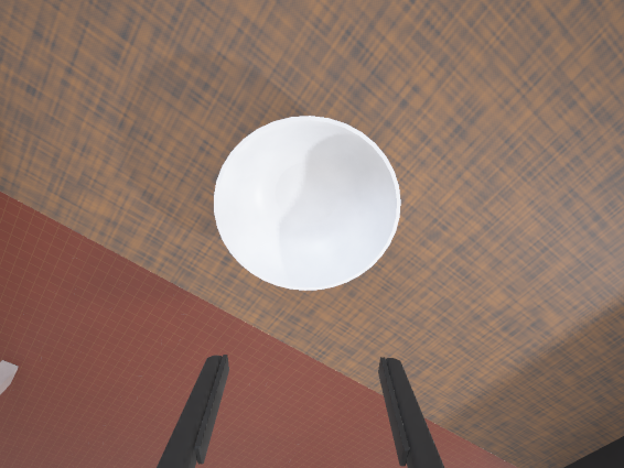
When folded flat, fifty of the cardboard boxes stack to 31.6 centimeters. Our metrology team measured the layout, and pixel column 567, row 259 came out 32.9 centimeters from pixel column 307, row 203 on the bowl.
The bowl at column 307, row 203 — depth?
37.1 centimeters from the camera.

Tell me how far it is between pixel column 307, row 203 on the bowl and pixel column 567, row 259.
That's given as 32.9 centimeters.

